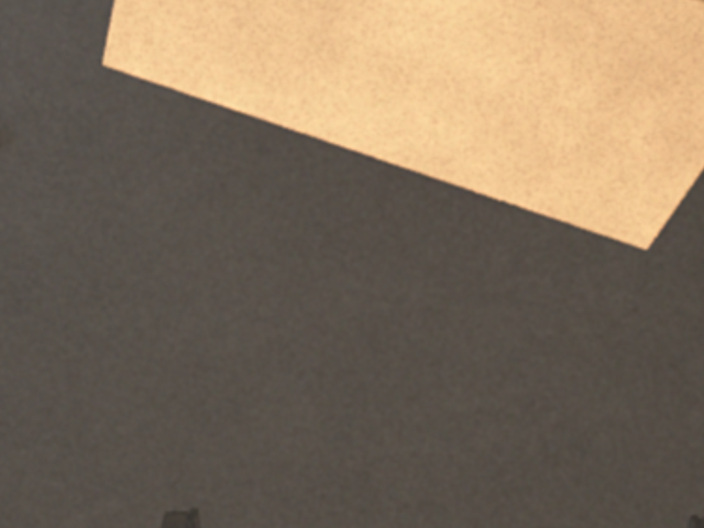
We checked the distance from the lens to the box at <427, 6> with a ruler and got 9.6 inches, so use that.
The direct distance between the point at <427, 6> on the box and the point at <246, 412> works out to 10.6 inches.
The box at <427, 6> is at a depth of 9.6 inches.
